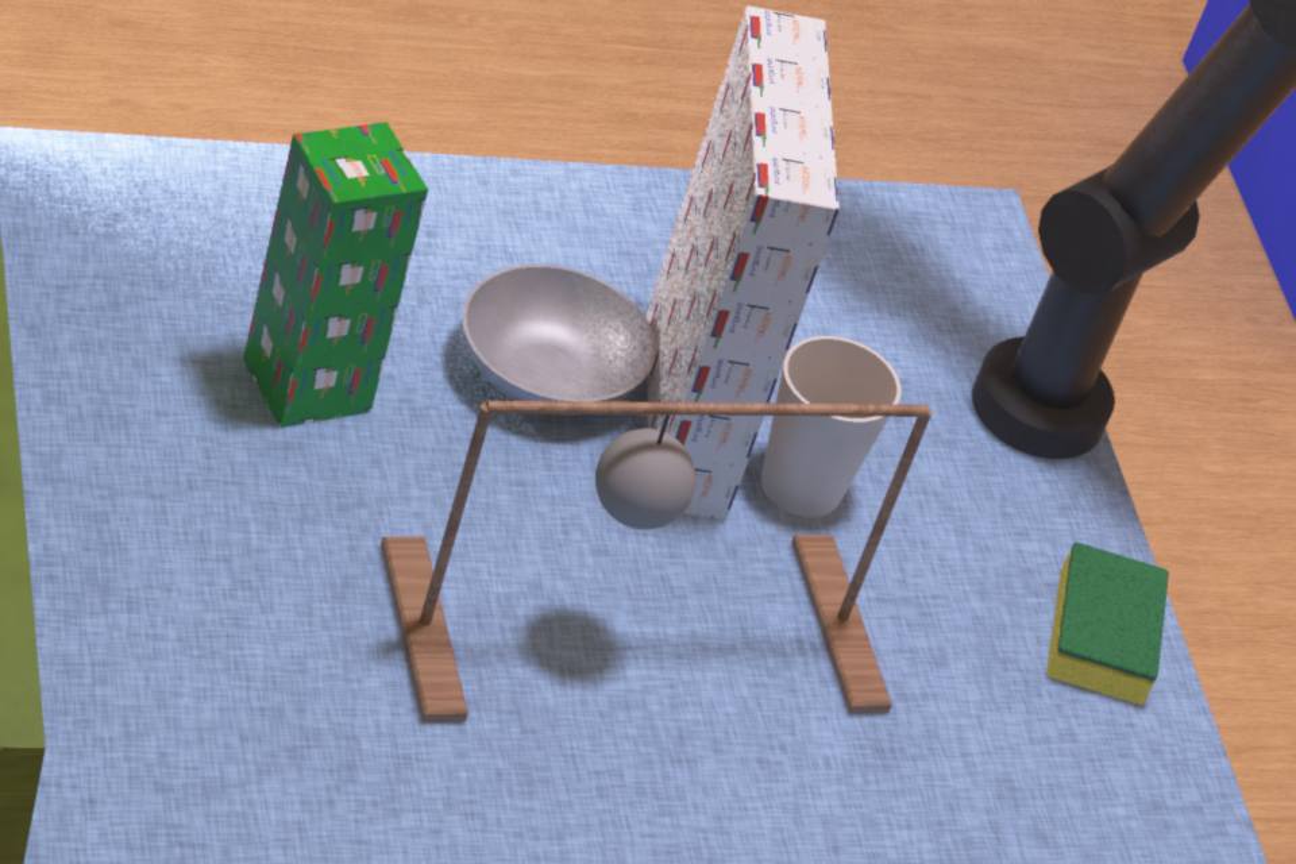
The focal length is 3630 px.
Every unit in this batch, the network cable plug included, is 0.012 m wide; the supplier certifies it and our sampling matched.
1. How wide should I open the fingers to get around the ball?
0.06 m
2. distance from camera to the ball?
2.36 m
